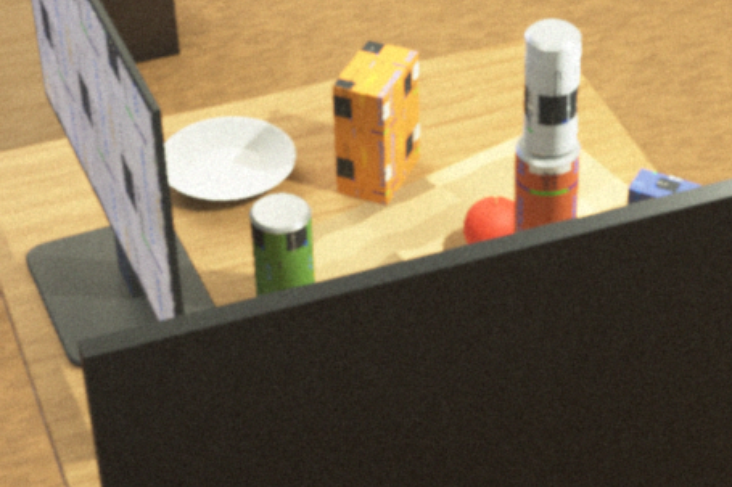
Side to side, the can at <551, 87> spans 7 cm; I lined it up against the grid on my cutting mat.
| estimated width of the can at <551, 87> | 7 cm |
